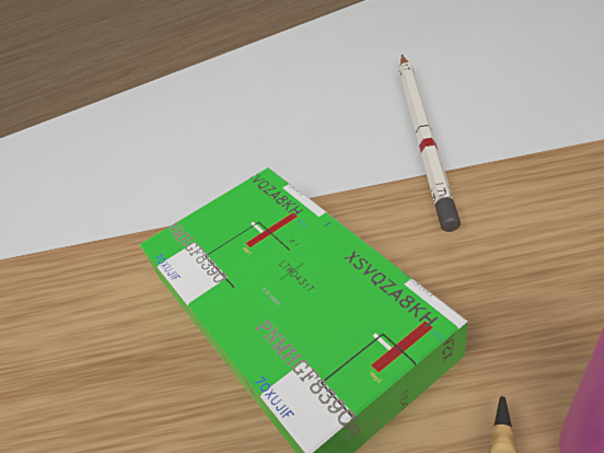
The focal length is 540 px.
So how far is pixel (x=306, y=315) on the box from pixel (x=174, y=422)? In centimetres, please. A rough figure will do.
~6 cm.
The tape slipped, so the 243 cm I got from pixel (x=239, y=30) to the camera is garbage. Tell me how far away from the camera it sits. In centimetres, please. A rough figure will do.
~245 cm.
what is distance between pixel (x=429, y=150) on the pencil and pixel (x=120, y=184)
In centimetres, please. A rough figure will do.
~16 cm.
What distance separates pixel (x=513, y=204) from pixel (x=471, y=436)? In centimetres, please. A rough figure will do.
~10 cm.
